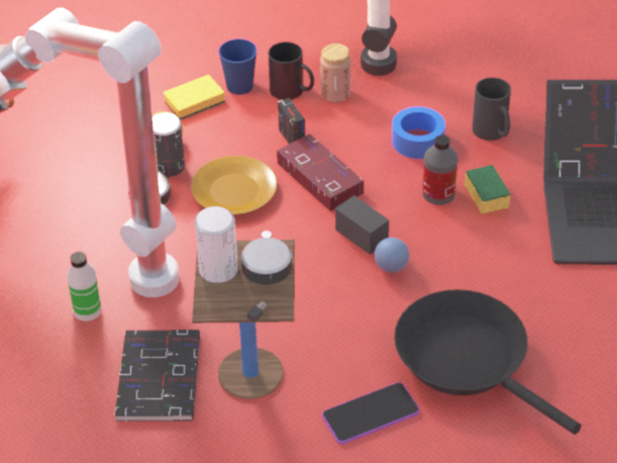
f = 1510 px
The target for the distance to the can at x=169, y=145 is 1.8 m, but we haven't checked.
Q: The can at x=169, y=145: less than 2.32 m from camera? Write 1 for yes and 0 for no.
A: 0
